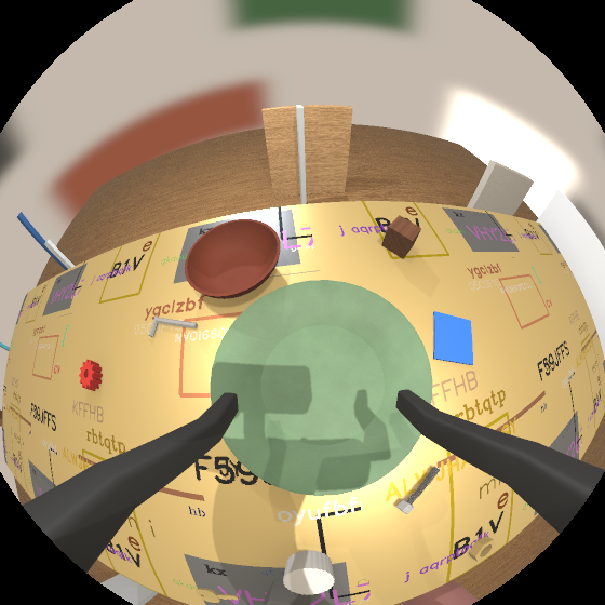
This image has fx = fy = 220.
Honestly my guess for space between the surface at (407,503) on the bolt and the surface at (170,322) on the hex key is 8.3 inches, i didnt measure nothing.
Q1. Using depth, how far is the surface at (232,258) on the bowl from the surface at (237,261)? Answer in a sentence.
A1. It's about 0.3 inches.

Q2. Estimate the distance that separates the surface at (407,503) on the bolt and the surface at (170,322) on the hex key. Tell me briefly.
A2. Roughly 10.5 inches.

